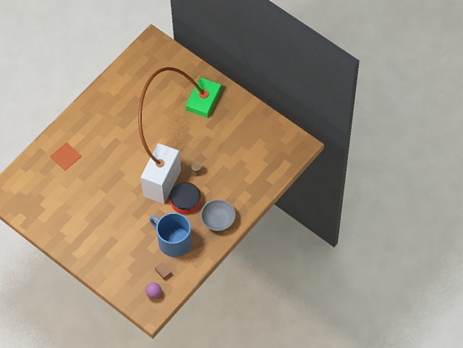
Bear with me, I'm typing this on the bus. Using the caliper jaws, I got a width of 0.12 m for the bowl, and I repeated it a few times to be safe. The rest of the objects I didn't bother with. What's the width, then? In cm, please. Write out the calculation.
Real span ≈ 12.0 cm (given)
So the width is 12.0 cm.
